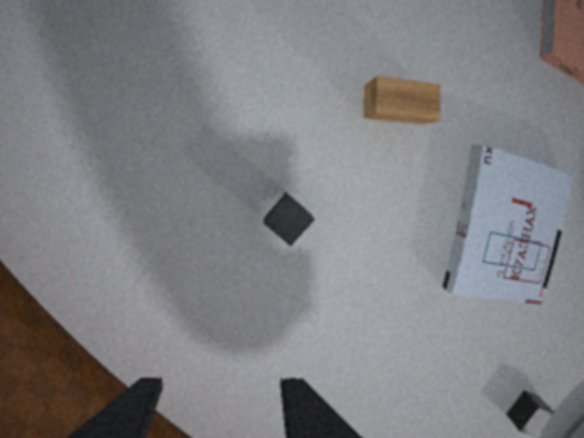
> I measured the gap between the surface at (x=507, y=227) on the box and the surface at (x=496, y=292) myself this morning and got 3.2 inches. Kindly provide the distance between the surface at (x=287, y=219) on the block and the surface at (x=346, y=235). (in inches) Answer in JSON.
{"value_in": 3.2}
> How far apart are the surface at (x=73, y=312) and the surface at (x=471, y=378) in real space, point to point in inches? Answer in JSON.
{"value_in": 22.1}
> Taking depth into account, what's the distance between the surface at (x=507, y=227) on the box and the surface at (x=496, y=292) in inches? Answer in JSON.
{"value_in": 3.2}
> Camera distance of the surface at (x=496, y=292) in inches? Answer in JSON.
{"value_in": 16.2}
